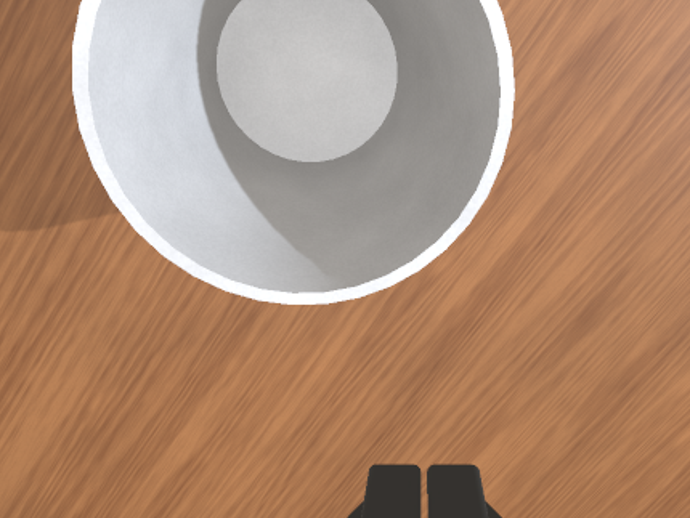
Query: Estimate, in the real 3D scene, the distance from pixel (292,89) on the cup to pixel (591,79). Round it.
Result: Roughly 10 cm.
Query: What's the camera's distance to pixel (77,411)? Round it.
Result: It's roughly 25 cm from the lens.
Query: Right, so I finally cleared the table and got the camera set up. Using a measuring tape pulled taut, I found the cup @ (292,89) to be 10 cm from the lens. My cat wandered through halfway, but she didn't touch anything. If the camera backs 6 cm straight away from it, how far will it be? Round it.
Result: It works out to 16 cm.
